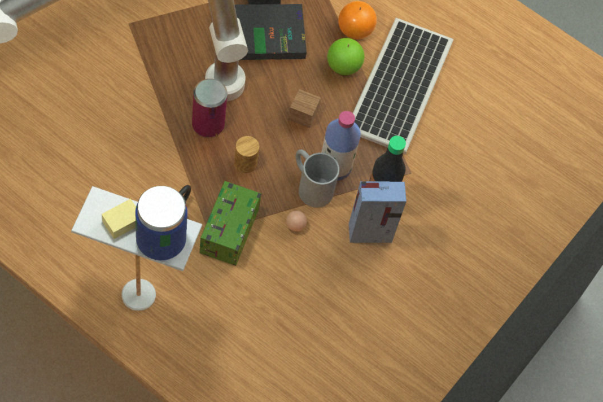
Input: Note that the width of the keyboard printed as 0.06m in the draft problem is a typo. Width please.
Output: 0.13m
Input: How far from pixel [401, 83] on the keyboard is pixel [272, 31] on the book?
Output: 0.29m
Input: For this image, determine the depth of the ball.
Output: 2.58m
